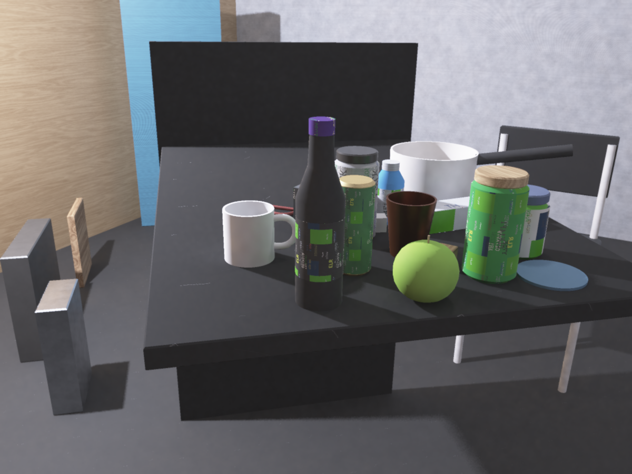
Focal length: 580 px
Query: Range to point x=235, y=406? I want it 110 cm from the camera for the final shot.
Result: 191 cm.
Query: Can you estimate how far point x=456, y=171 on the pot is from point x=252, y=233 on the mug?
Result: 44.9 cm.
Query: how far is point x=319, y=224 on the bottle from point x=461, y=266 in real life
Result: 27.8 cm.
